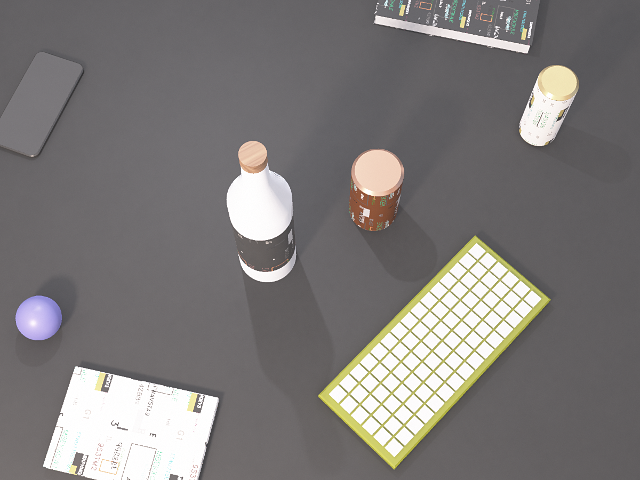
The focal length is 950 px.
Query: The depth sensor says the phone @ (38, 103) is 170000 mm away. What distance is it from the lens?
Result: I think there's been a mix-up: it looks like 1354 mm, not 170000 mm.
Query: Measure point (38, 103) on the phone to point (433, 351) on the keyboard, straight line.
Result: about 655 mm
